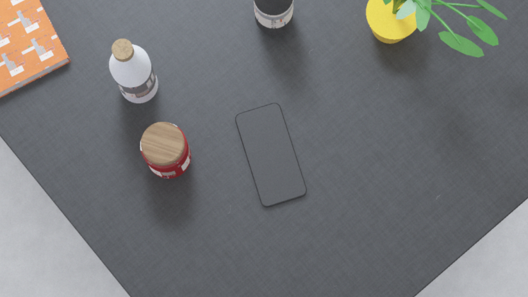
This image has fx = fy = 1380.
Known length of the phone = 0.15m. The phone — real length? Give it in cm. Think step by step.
Physical span = 15.0 cm (as stated)
Answer: 15.0 cm
